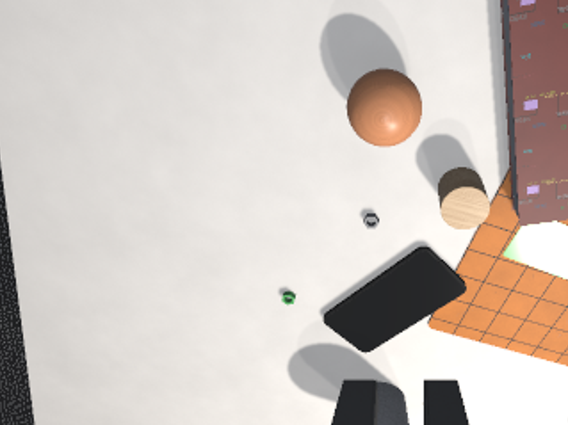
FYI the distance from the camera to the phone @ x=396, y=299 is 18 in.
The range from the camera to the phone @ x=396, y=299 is 18 in.
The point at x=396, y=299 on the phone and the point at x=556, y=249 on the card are 7 in apart.
